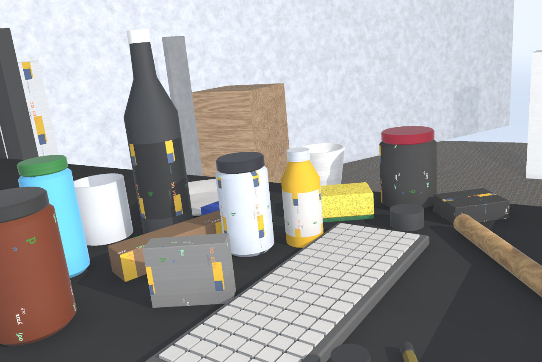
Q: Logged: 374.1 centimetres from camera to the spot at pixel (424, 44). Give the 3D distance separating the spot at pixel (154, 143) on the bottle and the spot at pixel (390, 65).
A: 334.8 centimetres
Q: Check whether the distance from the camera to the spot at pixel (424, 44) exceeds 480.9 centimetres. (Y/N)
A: N
